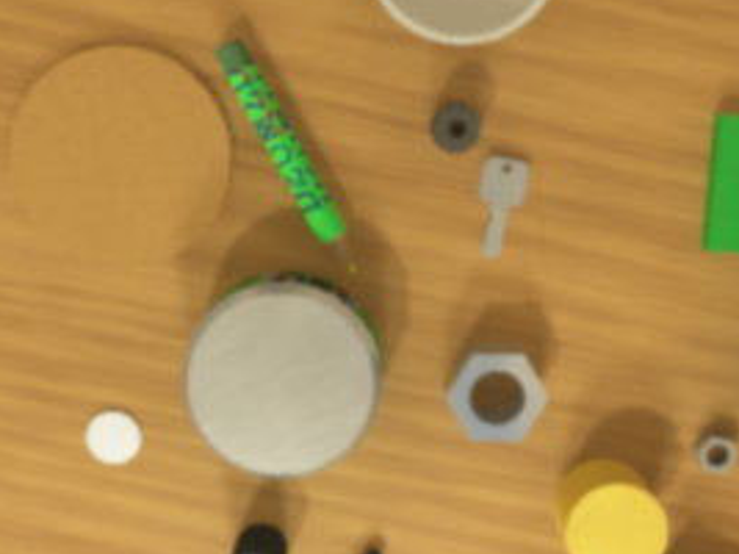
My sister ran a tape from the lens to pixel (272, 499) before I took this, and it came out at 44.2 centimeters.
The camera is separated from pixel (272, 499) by 44.2 centimeters.
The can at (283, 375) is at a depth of 39.4 centimeters.
